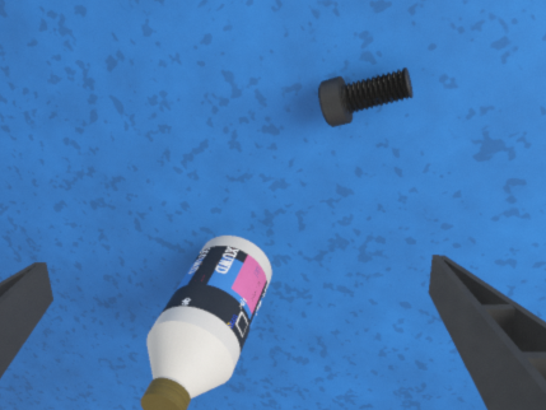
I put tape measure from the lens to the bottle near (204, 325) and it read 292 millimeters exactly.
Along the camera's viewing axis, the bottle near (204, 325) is 292 millimeters out.
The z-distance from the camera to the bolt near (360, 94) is 264 millimeters.
